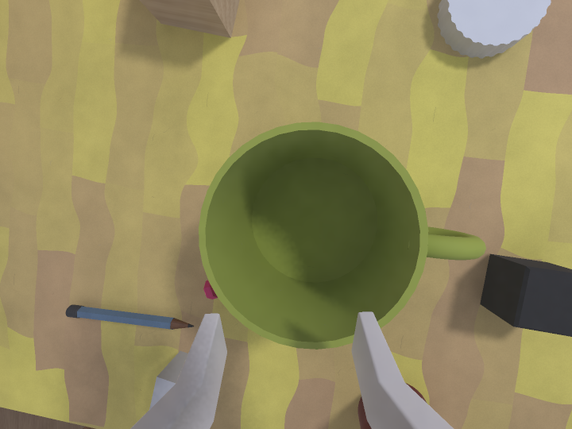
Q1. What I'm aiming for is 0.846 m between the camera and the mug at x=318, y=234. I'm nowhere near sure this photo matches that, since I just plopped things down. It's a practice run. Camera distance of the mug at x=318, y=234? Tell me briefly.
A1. The mug at x=318, y=234 has a depth from the camera of 0.187 m.

